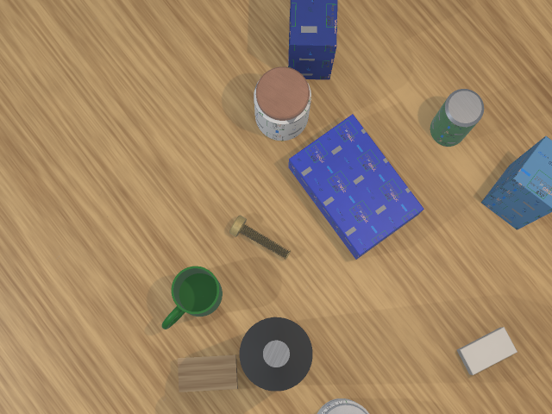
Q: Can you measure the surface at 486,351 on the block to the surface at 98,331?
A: 0.55 m
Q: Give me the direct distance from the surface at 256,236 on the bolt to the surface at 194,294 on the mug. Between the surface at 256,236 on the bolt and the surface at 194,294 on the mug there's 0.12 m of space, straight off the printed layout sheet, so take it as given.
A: 0.12 m
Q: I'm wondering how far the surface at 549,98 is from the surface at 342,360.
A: 0.49 m
